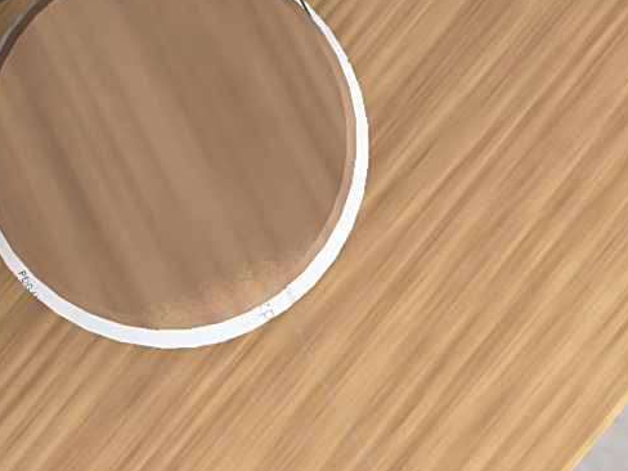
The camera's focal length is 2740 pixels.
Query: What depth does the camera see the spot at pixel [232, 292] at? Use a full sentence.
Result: The range from the camera to the spot at pixel [232, 292] is 20.2 in.
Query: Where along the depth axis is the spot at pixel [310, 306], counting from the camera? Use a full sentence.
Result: Relative to the camera, the spot at pixel [310, 306] sits at a depth of 24.5 in.
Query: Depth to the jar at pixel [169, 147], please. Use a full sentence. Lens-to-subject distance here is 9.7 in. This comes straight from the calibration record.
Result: The camera sees the jar at pixel [169, 147] at a depth of 9.7 in.
